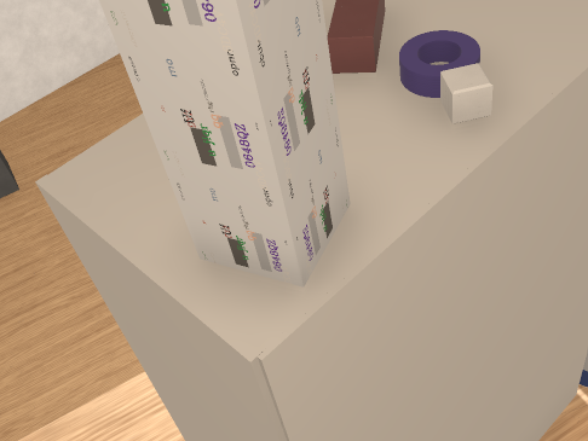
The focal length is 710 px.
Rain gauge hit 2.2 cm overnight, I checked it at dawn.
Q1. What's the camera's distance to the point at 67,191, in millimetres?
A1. Looks like 509mm.

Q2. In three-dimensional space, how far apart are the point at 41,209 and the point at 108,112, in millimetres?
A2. About 600mm.

